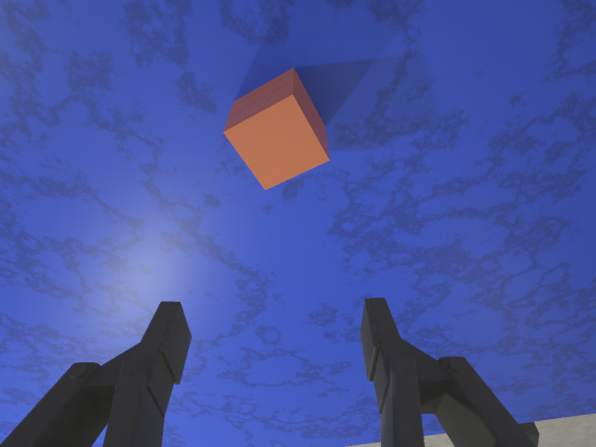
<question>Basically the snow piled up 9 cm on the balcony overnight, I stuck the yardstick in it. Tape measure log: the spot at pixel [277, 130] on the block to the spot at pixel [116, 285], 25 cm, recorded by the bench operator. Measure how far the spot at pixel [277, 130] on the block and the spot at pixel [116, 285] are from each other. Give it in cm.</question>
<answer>25 cm</answer>
